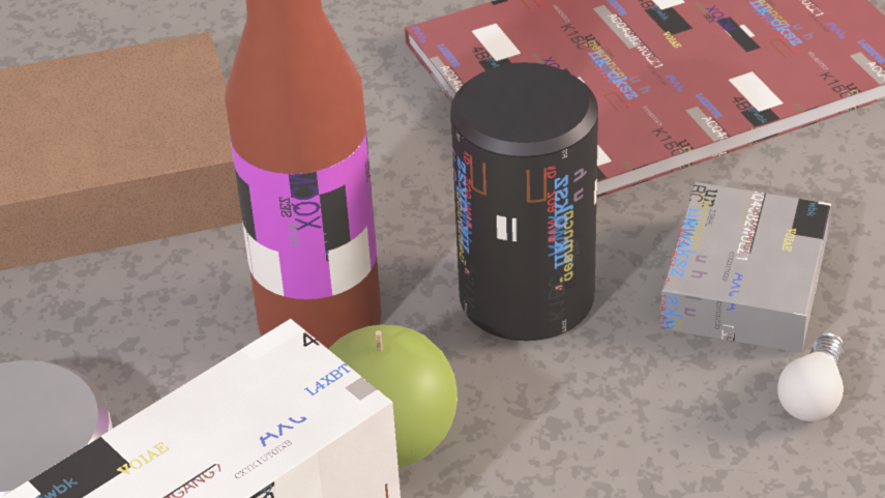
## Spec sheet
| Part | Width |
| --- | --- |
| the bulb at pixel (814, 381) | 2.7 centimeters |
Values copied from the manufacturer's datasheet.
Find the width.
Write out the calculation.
True size = 2.7 cm (from the question)
Answer: 2.7 cm
